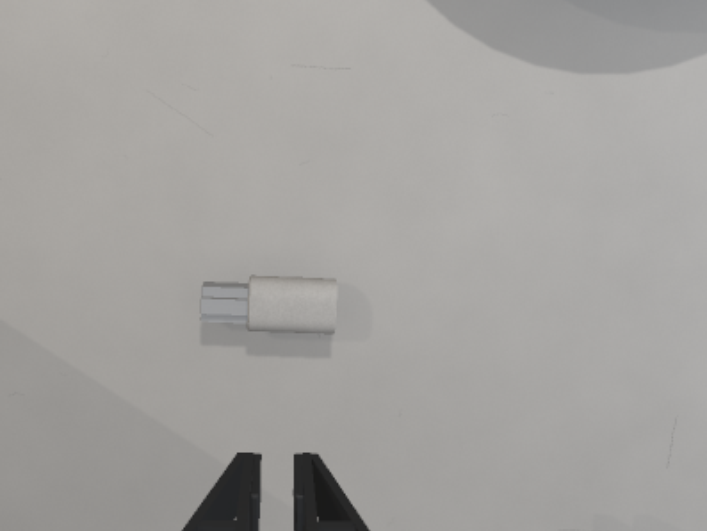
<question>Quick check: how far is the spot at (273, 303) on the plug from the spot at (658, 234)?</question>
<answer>130 mm</answer>
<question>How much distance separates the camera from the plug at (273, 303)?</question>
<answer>225 mm</answer>
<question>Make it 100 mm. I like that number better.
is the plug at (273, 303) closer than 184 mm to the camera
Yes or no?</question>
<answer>No</answer>
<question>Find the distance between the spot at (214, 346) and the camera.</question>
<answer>239 mm</answer>
